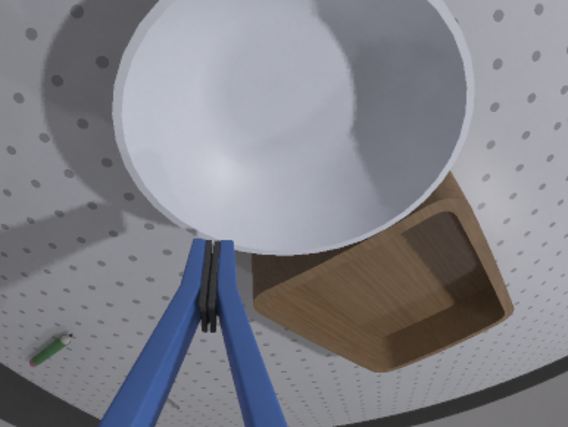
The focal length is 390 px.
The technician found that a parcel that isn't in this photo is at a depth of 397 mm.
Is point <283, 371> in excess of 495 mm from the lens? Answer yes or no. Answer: No.
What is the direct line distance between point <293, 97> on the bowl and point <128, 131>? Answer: Around 61 mm.
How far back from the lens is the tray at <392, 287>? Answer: Around 246 mm.
